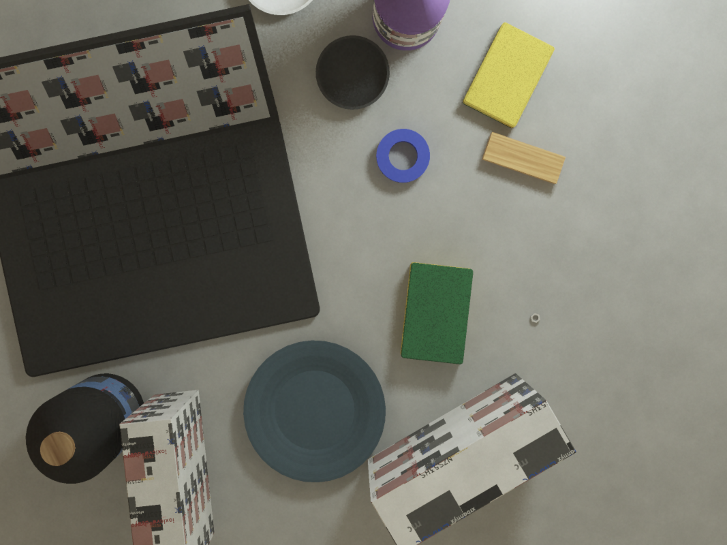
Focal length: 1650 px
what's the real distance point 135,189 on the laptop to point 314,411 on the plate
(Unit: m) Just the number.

0.32

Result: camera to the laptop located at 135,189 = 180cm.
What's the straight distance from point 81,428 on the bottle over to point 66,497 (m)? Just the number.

0.3

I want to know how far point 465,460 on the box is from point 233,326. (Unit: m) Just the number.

0.38

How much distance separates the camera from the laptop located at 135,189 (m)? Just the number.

1.8

